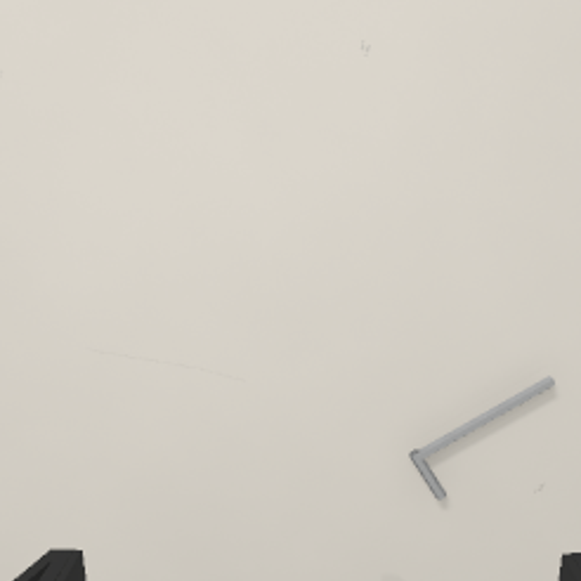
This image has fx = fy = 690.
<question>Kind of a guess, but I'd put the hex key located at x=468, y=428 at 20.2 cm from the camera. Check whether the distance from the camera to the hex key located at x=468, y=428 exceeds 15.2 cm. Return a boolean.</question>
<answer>true</answer>
